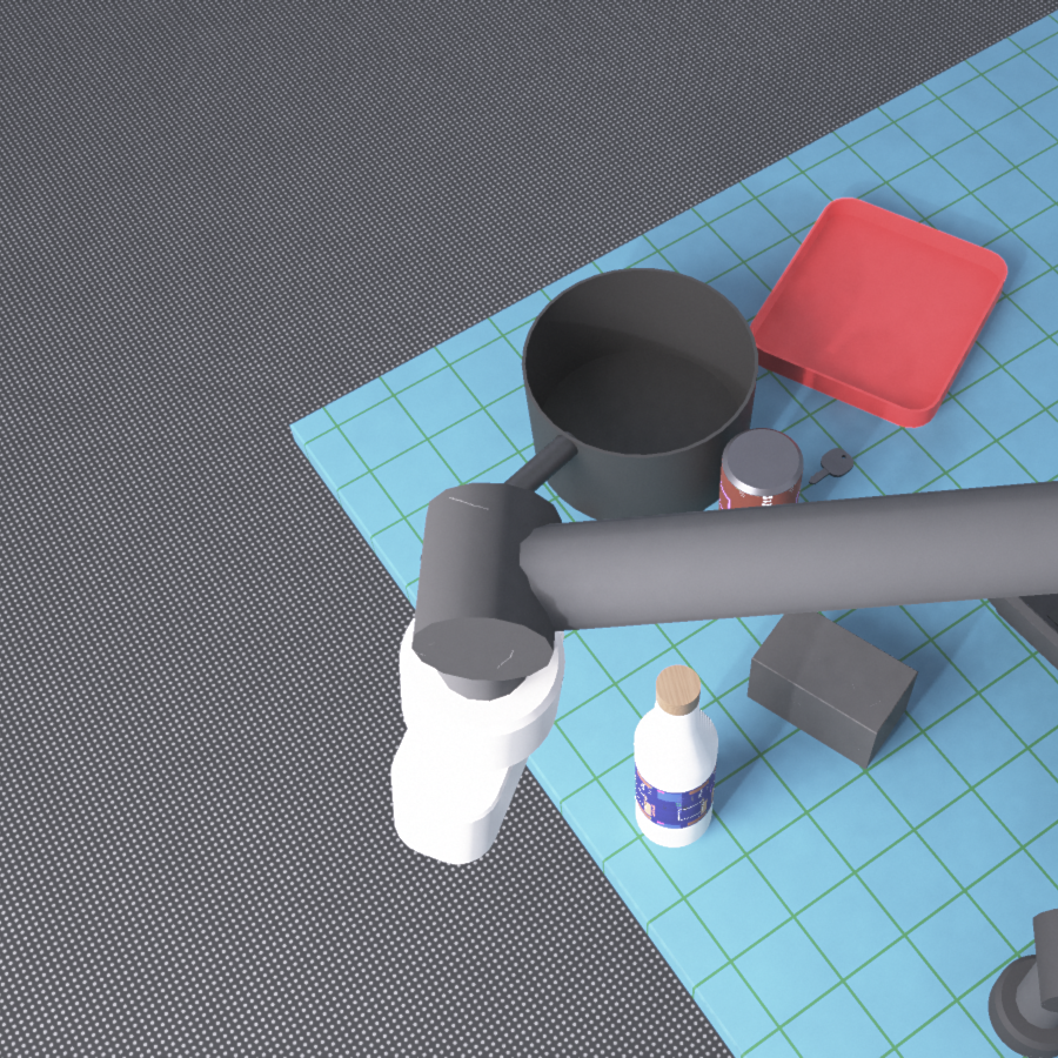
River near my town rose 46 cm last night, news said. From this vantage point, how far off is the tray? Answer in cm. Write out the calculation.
Physical size ~ 19.3 cm
Edges: (786, 270), (970, 349)
Size in the image = sqrt((970 - 786)**2 + (349 - 270)**2) = 200 px
Focal length ~ 1580 px
Distance from the camera = focal length * physical size / size in the image = 1580 * 19.3 / 200 = 152.5 cm
